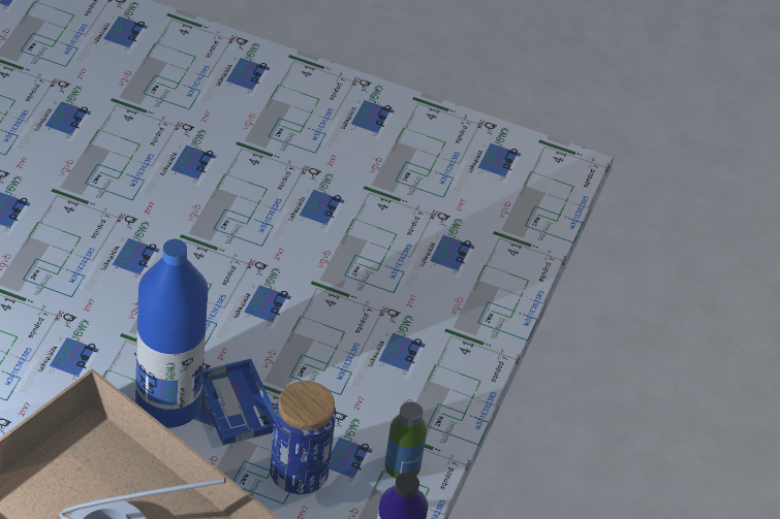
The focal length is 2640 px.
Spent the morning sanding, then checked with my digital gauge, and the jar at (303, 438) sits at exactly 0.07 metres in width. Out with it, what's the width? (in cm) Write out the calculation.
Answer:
Actual span ≈ 7.0 cm (given)
No estimate is needed, so the answer is 7.0 cm.
